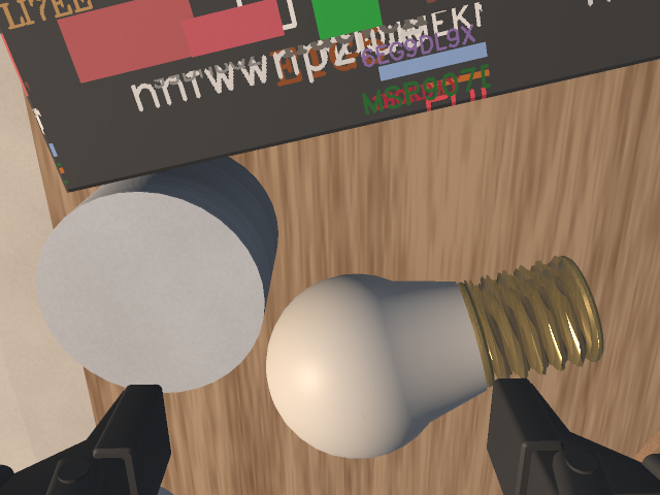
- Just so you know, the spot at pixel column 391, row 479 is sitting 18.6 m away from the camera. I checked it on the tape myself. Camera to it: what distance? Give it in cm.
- Roughly 18.6 centimetres. The 18.6 m figure must have the wrong number or unit.
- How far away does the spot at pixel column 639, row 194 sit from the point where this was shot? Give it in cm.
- 14.9 centimetres
